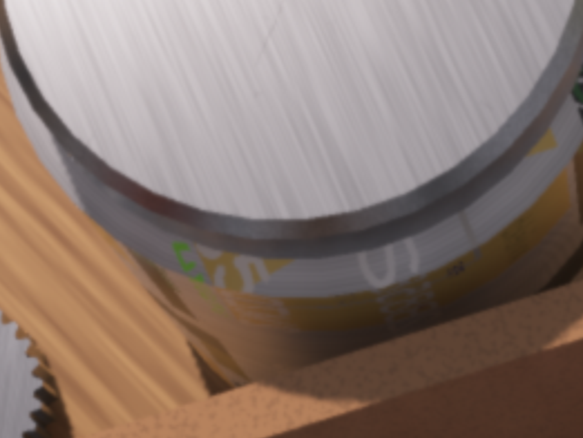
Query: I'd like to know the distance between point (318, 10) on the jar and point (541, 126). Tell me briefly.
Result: It comes to 31 mm.
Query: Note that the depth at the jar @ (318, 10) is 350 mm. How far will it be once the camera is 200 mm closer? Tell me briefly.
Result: That would be 150 mm.
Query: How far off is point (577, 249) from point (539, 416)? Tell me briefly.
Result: I get 25 mm.
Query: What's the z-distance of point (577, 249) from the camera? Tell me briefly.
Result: That's 410 mm.
